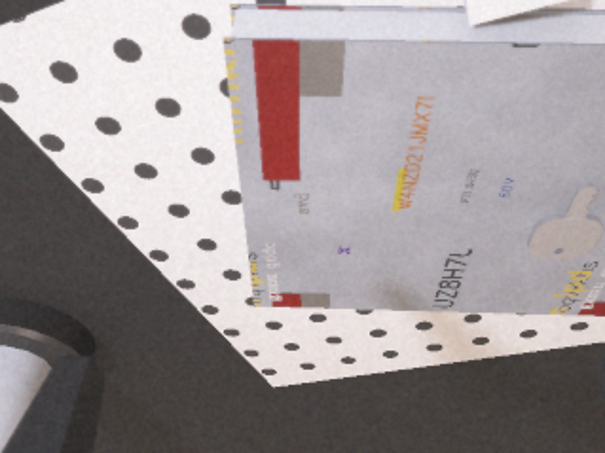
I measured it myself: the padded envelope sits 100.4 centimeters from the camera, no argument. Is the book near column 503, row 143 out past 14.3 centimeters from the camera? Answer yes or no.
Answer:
yes
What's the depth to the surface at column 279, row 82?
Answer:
19.8 centimeters
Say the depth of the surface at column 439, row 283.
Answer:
28.6 centimeters
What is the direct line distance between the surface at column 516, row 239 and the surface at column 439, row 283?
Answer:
4.4 centimeters
